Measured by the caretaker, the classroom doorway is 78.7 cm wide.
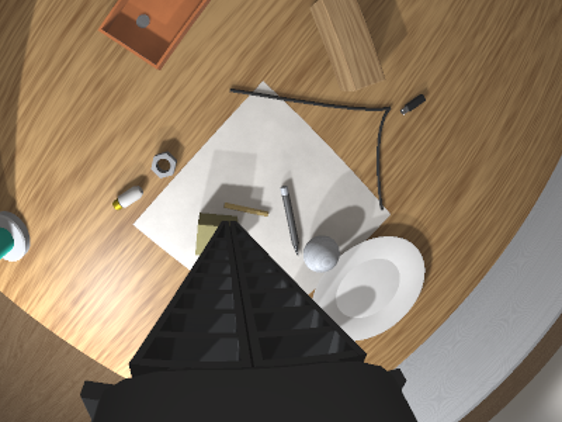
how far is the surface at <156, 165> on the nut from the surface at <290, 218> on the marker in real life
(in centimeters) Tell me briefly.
About 21 cm, straight-line.
